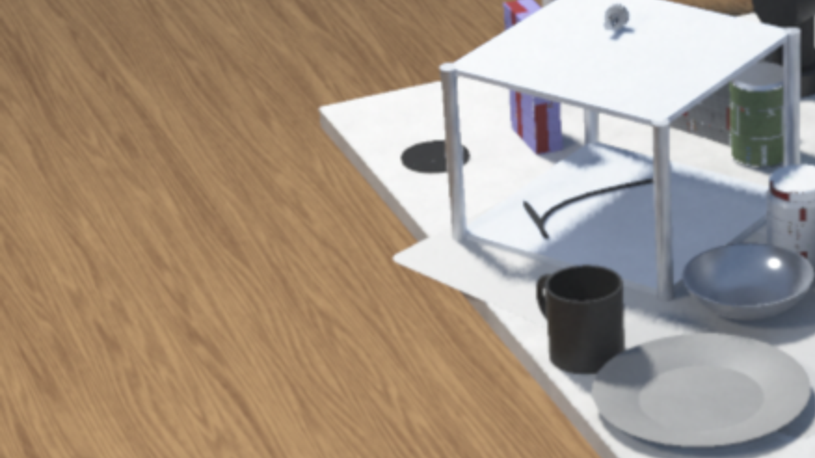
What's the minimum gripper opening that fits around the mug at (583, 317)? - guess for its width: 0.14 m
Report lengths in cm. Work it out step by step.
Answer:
Distance ≈ 316.3 cm
Opposite edges: (547, 321), (623, 317)
Size in pixels = √((623 − 547)² + (321 − 317)²) = 76 px
Focal length ≈ 2970 px
True size = distance × size in pixels ÷ focal length = 316.3 × 76 ÷ 2970 = 8.1 cm
